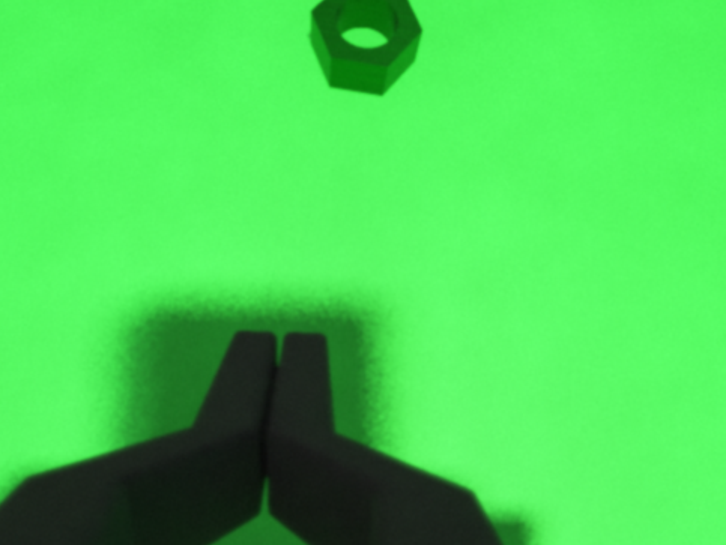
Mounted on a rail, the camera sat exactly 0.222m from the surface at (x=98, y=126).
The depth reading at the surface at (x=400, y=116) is 0.232m.
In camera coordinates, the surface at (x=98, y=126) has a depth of 0.222m.
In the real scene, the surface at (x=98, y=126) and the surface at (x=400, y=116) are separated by 0.099m, point to point.
